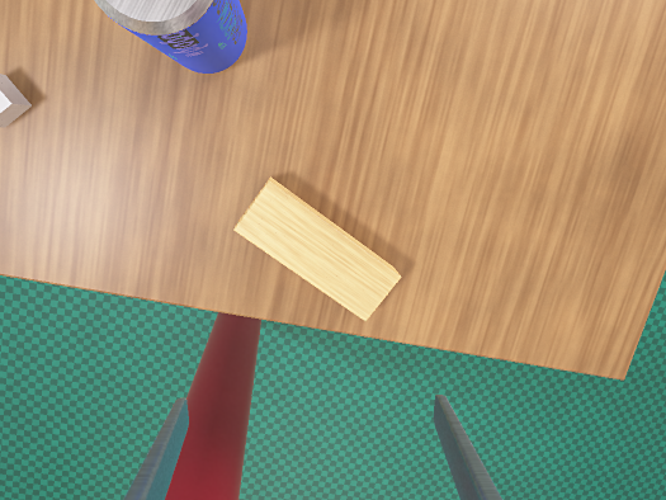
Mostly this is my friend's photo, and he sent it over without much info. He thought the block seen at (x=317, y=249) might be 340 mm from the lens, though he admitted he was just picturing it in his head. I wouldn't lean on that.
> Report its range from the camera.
The distance from the camera to the block seen at (x=317, y=249) is 316 mm.
